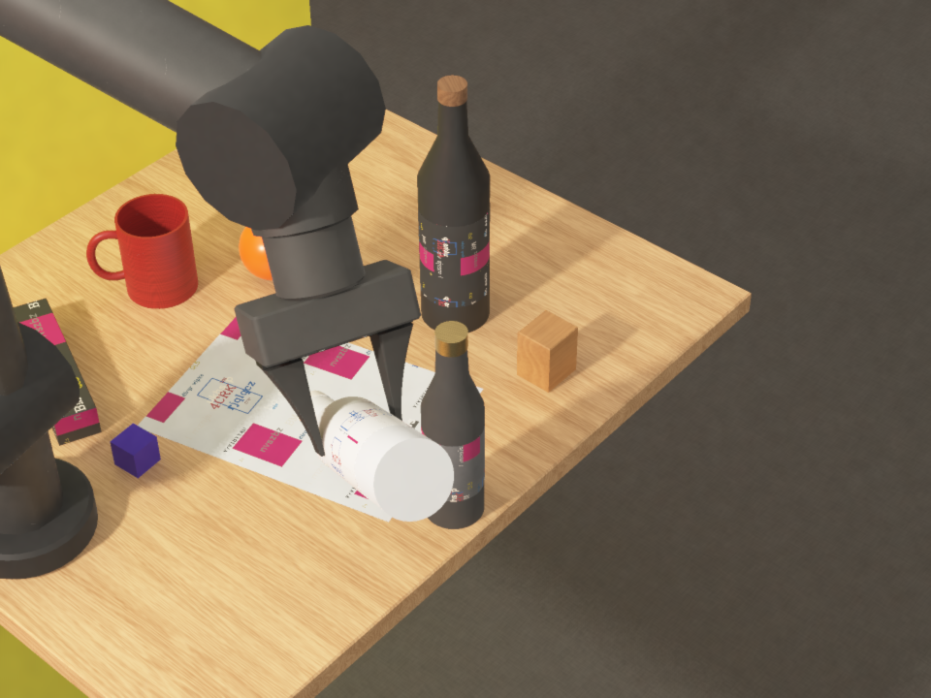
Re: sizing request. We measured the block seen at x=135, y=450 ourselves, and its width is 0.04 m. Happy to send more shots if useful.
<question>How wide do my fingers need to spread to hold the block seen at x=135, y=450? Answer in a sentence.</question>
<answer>The answer is 0.04 m.</answer>
